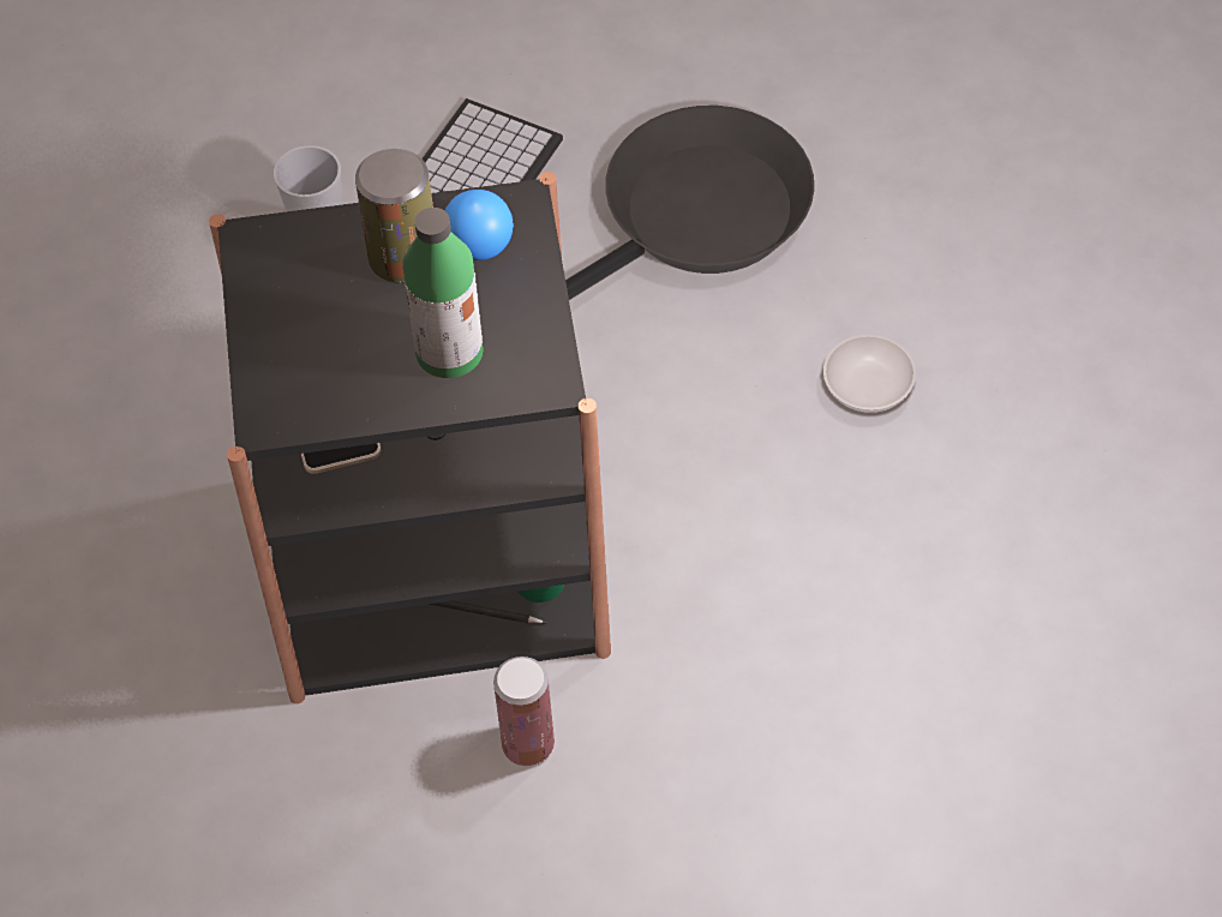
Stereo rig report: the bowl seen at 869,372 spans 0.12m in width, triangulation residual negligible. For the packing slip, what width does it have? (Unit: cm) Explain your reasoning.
Physical span = 12.0 cm (from the question)
There's nothing to calculate: the width is 12.0 cm.
